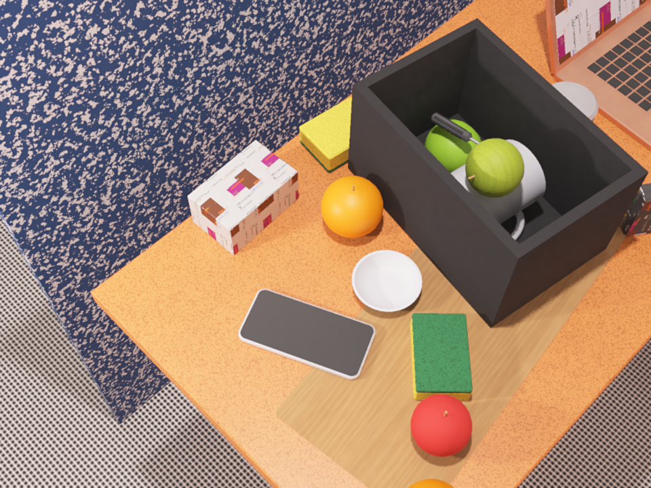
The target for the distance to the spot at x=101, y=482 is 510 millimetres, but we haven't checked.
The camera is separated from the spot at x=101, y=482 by 1816 millimetres.
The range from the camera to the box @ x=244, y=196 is 1089 millimetres.
